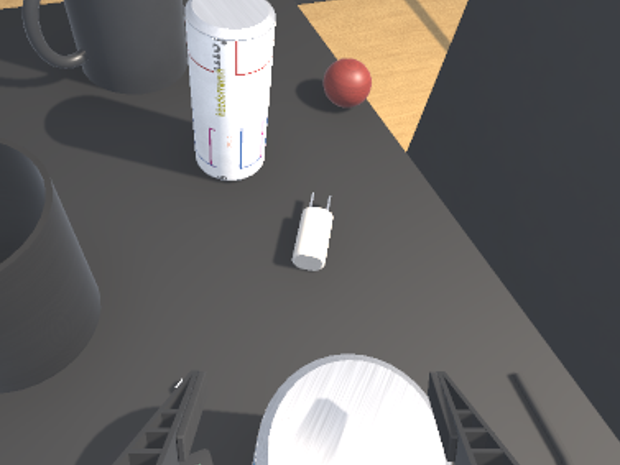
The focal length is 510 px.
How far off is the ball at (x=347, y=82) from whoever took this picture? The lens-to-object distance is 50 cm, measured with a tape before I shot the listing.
50 cm.
